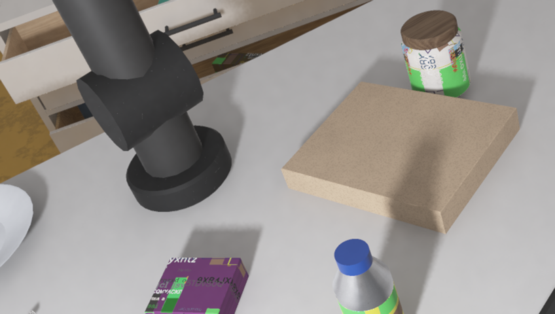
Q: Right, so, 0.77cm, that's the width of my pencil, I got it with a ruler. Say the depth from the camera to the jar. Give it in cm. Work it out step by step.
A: True span ≈ 6.9 cm
Edges: (405, 61), (464, 50)
Span in pixels = √((464 - 405)² + (61 - 50)²) = 60 px
Focal length ≈ 800 px
Distance from the camera = focal length × true span / span in pixels = 800 × 6.9 / 60 = 92.0 cm
